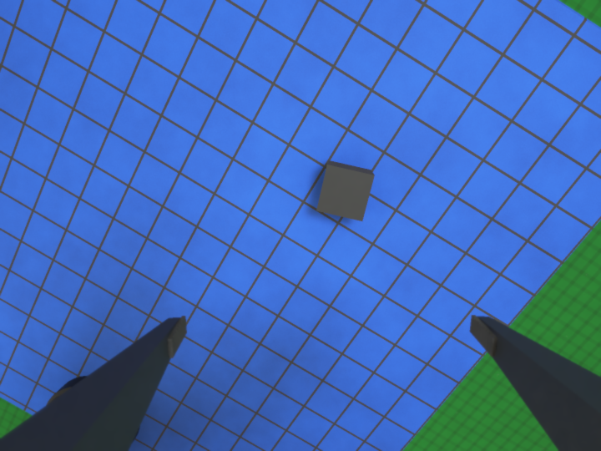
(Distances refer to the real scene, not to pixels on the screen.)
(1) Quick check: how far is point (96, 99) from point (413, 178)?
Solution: 263 millimeters
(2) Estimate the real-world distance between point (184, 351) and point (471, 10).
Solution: 366 millimeters
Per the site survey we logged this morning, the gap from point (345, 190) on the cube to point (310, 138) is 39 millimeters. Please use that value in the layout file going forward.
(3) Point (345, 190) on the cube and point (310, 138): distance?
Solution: 39 millimeters
